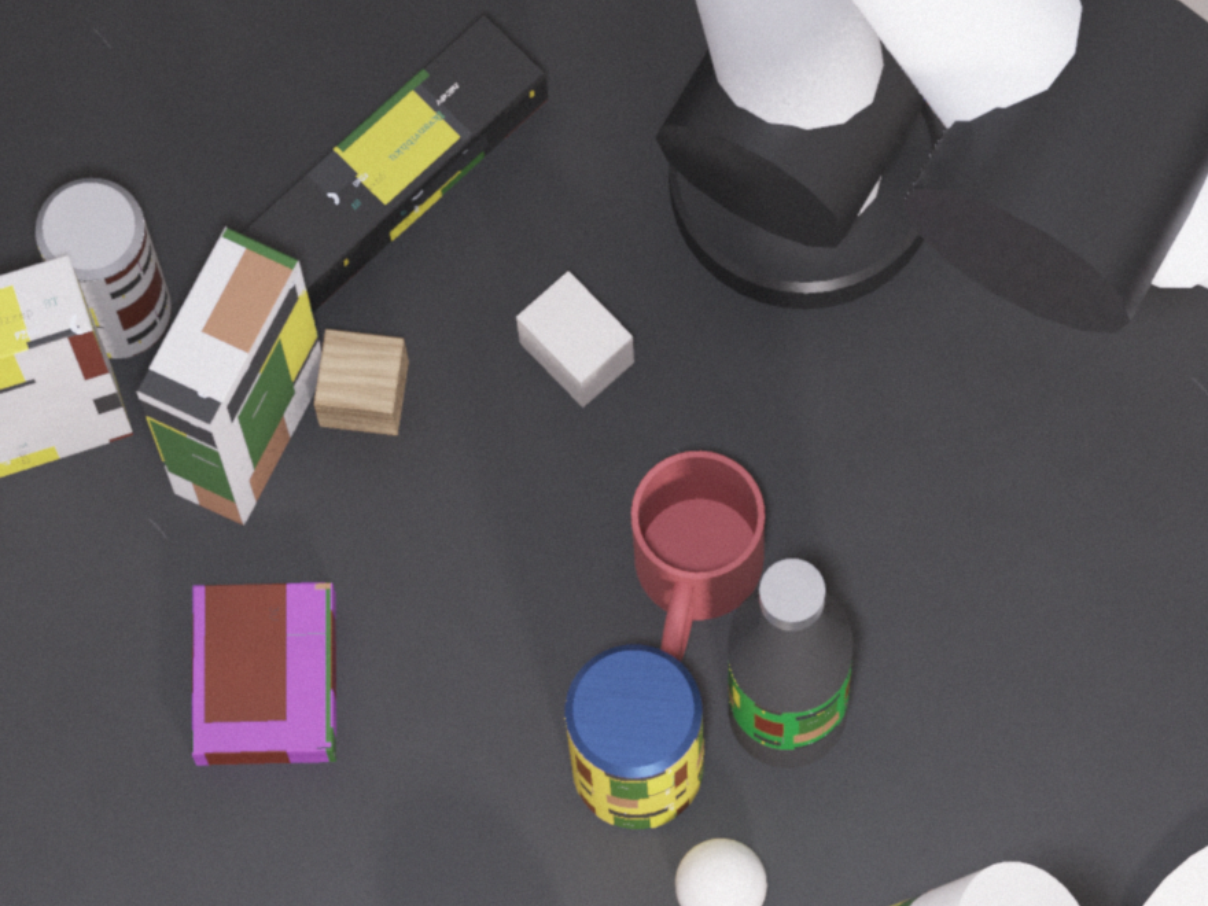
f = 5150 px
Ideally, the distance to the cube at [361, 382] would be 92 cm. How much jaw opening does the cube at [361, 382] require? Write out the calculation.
Distance from the camera ≈ 259.9 cm
Opposite edges: (318, 377), (404, 387)
Apparent size = √((404 − 318)² + (387 − 377)²) = 87 px
Physical size = distance from the camera × apparent size ÷ focal length = 259.9 × 87 ÷ 5150 = 4.4 cm
